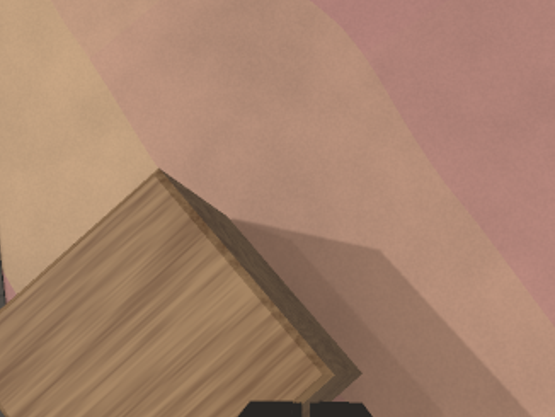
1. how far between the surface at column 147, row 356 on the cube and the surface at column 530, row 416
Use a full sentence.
The 3D distance between the surface at column 147, row 356 on the cube and the surface at column 530, row 416 comes to 9.1 cm.
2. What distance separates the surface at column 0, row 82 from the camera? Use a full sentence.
The surface at column 0, row 82 sits 22.2 cm from the camera.
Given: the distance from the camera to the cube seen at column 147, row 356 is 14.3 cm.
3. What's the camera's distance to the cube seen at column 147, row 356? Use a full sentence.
The distance from the camera to the cube seen at column 147, row 356 is 14.3 cm.
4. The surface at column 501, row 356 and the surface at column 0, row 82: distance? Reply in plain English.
Straight-line distance, the surface at column 501, row 356 to the surface at column 0, row 82: 15.4 cm.
